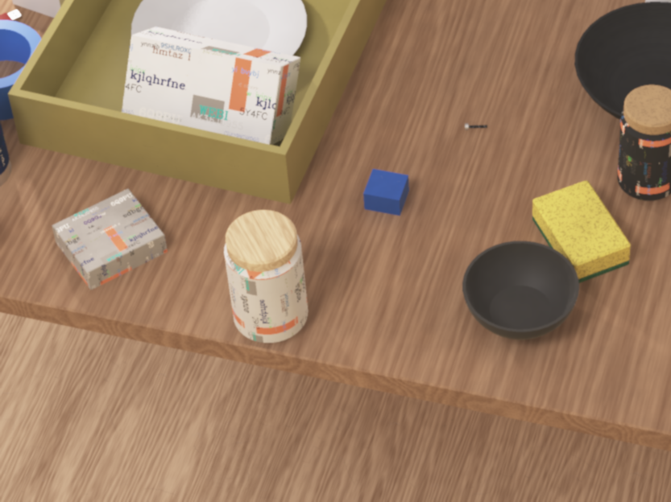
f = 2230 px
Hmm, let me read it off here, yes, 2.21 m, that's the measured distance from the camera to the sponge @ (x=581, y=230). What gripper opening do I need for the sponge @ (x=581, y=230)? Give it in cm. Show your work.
Distance ≈ 221.0 cm, as given
Endpoints: (555, 249), (609, 213)
Apparent size = √((609 - 555)² + (249 - 213)²) = 65 px
Physical size = distance · apparent size / focal length = 221.0 · 65 / 2230 = 6.4 cm
